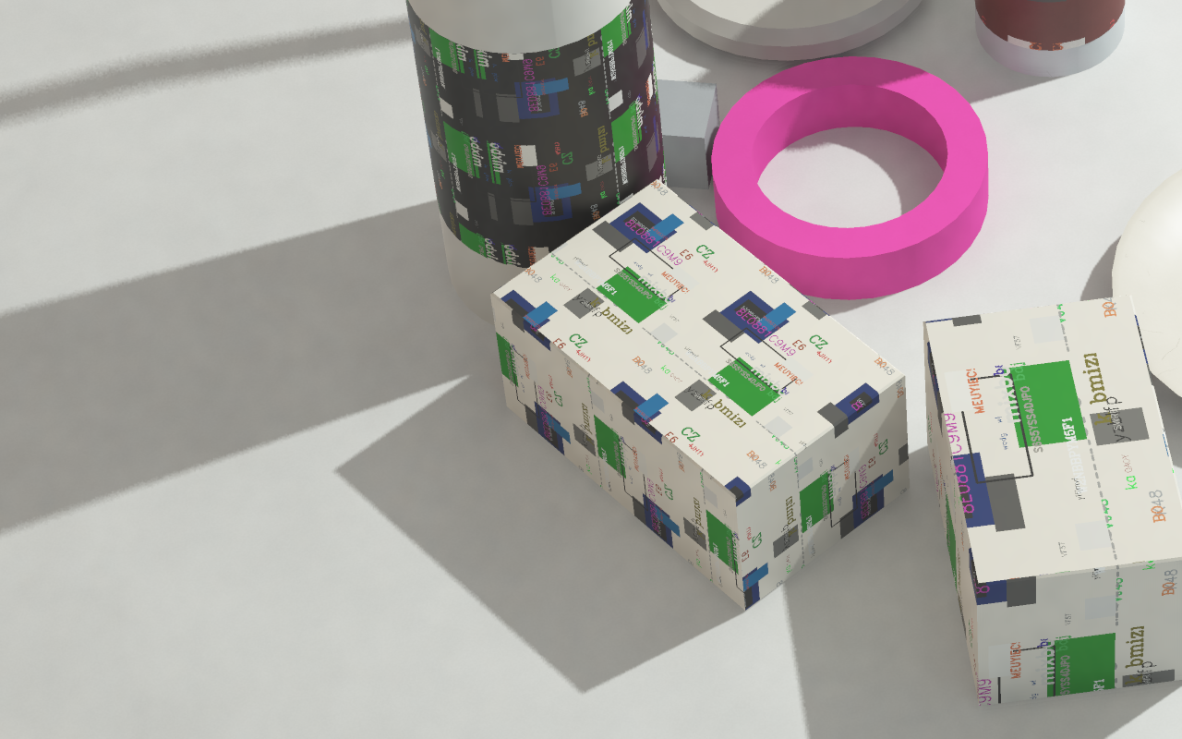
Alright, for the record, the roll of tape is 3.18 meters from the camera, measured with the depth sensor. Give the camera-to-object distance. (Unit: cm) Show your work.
Distance from the camera = 318.0 cm (as stated)
No estimate is needed, so the answer is 318.0 cm.
